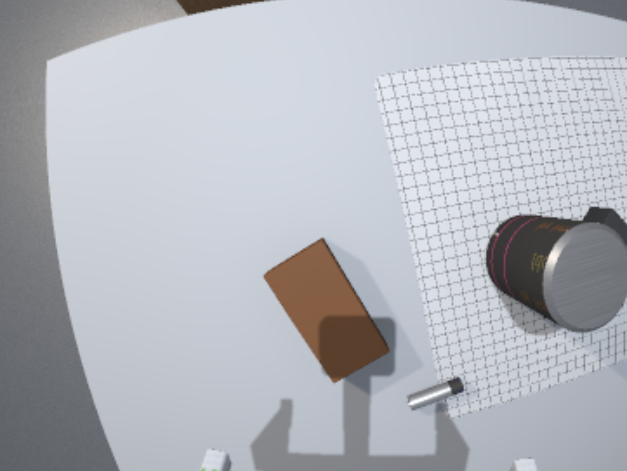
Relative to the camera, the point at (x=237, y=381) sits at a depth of 14 inches.
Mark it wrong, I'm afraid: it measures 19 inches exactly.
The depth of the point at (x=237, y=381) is 19 inches.
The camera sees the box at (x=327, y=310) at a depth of 17 inches.
